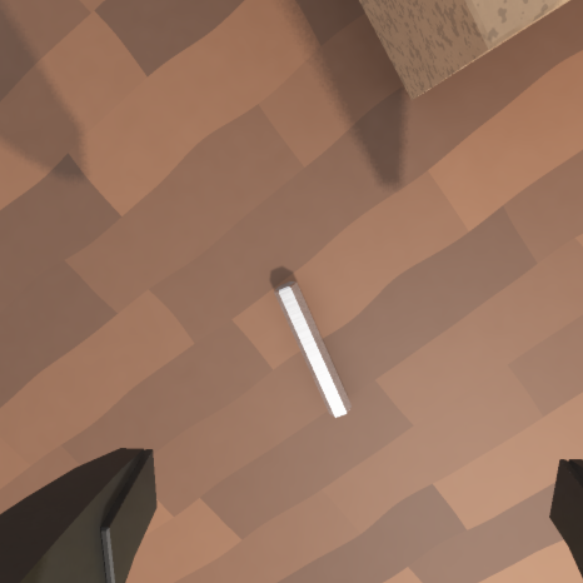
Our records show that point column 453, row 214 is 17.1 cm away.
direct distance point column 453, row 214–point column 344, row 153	4.5 cm
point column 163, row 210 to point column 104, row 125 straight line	3.5 cm
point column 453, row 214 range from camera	17.1 cm
